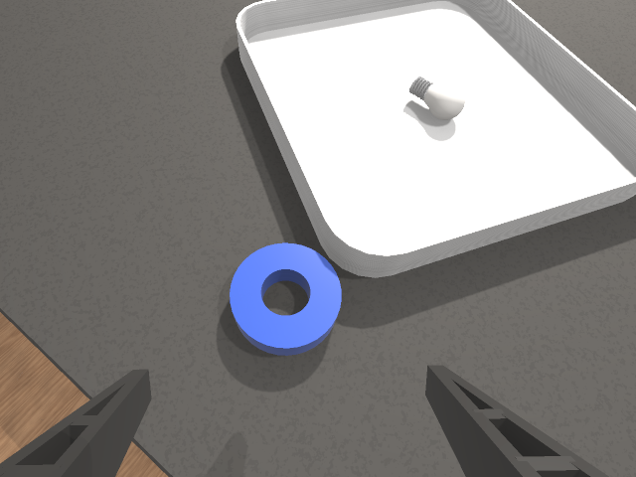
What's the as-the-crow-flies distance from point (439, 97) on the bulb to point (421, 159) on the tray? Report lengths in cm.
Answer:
Just about 6 cm.
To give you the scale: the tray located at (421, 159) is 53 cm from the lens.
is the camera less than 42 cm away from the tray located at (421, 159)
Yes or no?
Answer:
no
